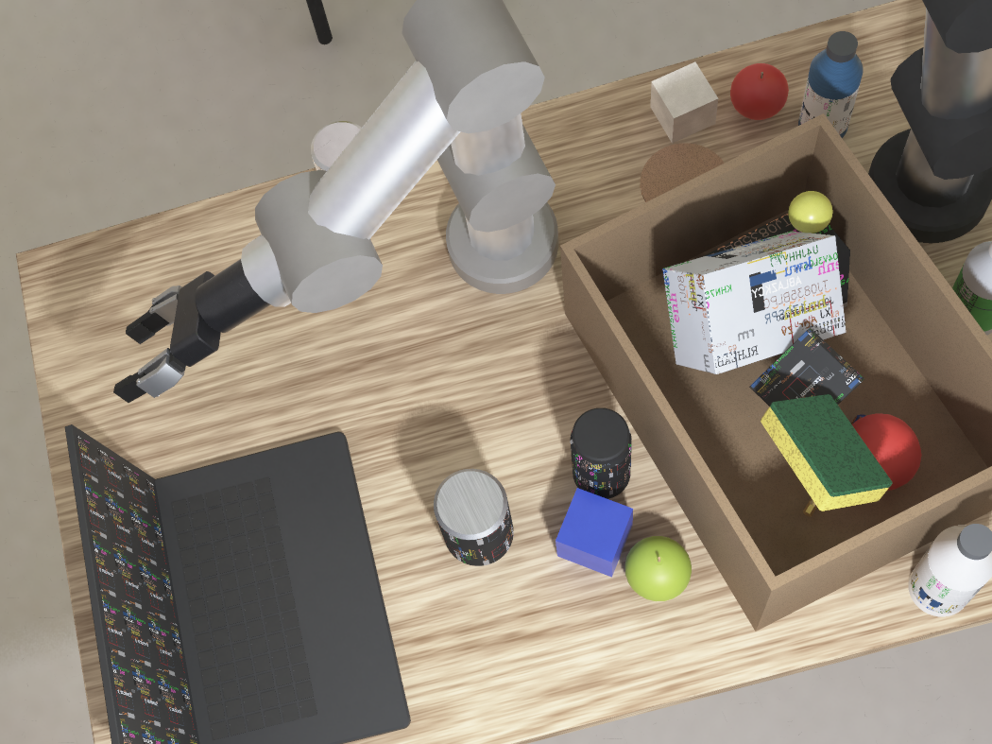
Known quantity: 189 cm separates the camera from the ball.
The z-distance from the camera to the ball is 189 cm.
